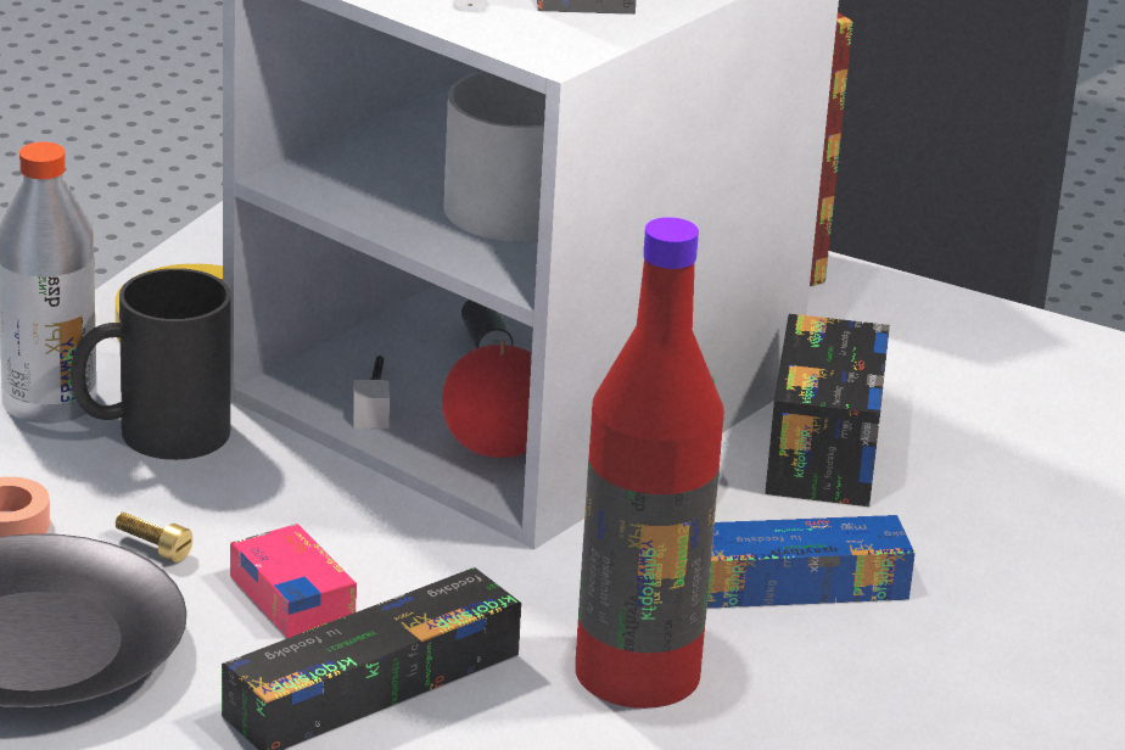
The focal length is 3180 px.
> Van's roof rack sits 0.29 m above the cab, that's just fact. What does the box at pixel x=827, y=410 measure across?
0.07 m
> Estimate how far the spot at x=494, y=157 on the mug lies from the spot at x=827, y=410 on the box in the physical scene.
0.27 m
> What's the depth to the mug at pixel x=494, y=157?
2.02 m
